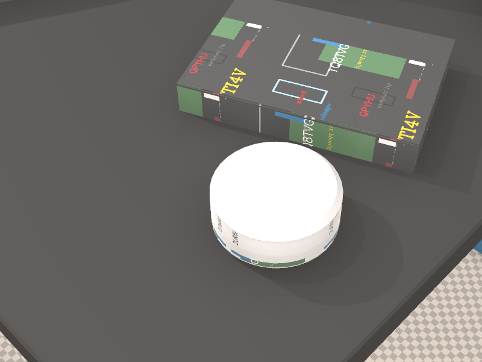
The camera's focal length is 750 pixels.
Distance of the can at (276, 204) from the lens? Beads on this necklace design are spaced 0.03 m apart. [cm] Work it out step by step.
Physical size: about 8.2 cm
Endpoints: (210, 205), (341, 205)
Size in pixels = 341 - 210 = 131 px
Distance = focal length * physical size / size in pixels = 750 * 8.2 / 131 = 46.9 cm
